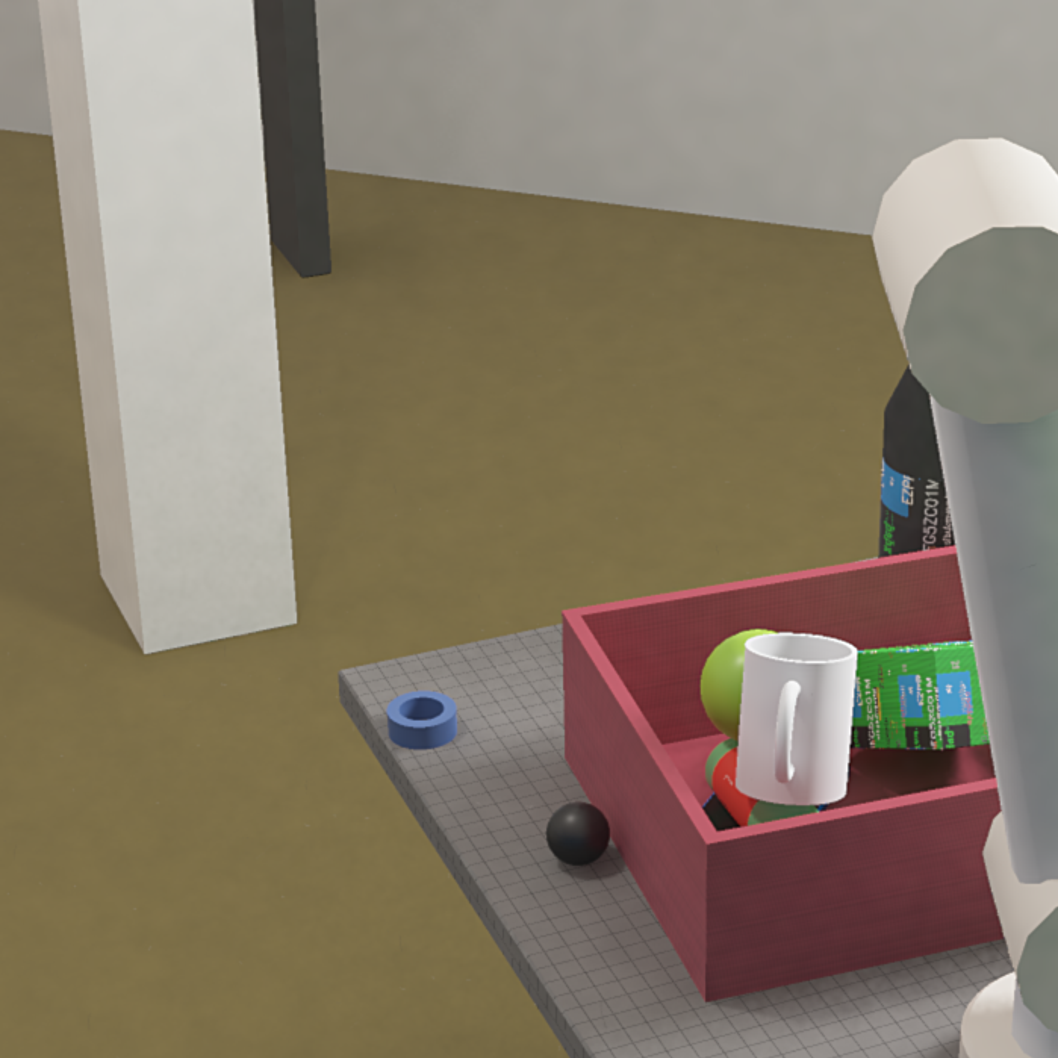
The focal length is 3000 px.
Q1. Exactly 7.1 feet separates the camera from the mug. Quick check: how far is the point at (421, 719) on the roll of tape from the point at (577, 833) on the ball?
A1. Roughly 0.9 feet

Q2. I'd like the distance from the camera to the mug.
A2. 7.1 feet

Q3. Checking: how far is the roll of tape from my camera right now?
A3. Roughly 8 feet

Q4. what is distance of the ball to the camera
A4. Roughly 7.3 feet

